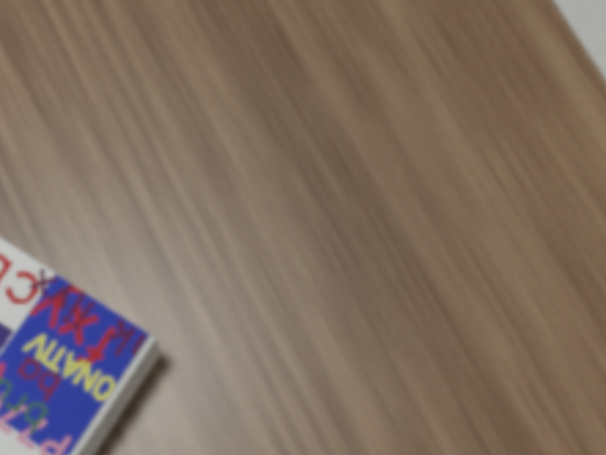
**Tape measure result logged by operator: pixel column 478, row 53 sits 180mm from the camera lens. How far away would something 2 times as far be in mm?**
360mm

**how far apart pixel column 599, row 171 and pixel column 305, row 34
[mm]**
57mm

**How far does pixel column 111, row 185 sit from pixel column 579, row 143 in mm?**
82mm

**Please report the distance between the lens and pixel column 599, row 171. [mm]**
175mm

